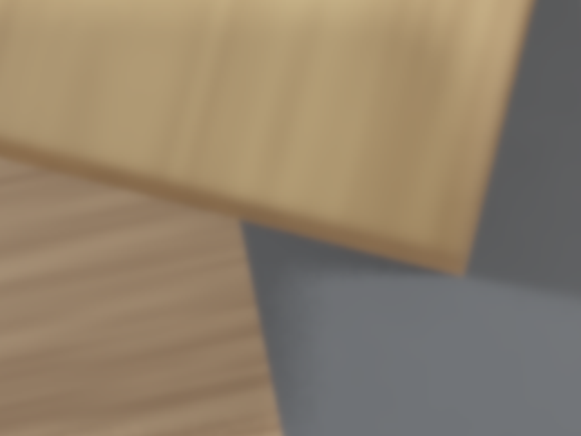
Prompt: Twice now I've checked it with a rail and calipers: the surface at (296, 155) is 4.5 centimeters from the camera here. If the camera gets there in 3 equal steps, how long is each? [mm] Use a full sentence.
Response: That would be 15 mm.

